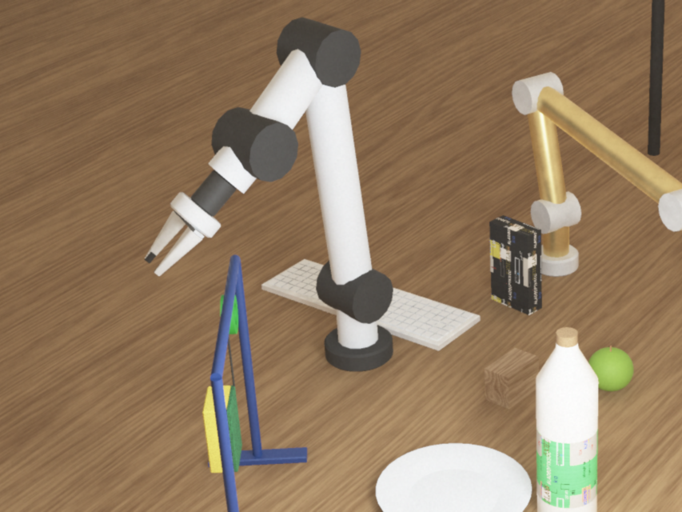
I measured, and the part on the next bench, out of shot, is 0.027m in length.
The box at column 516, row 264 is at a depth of 2.69m.
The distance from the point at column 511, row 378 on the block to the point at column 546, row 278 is 0.47m.
